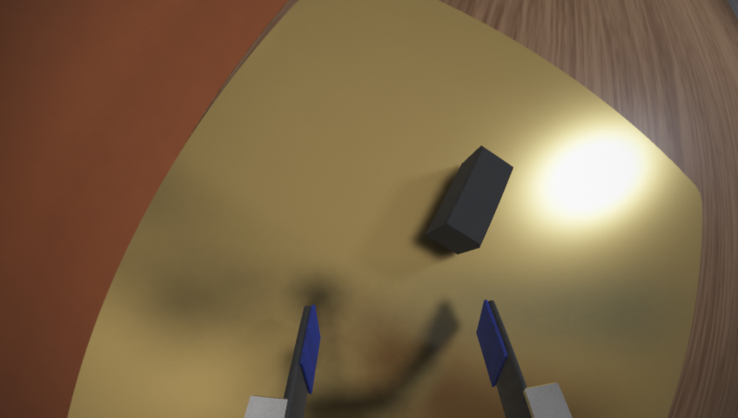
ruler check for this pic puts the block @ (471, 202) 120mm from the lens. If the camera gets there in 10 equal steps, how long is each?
12mm.
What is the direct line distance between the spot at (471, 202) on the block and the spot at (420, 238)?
28mm.
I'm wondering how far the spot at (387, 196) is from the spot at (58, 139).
1013mm.
